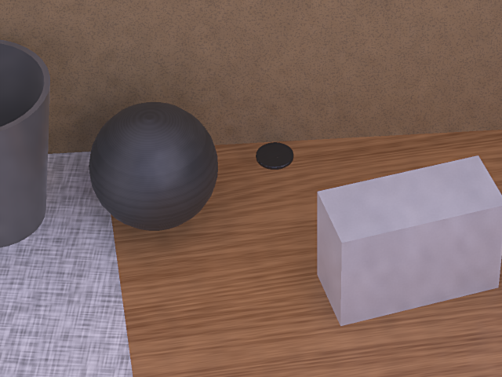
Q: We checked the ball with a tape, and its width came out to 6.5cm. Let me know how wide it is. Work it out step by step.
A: Physical size = 6.5 cm (given)
No estimate is needed, so the answer is 6.5 cm.
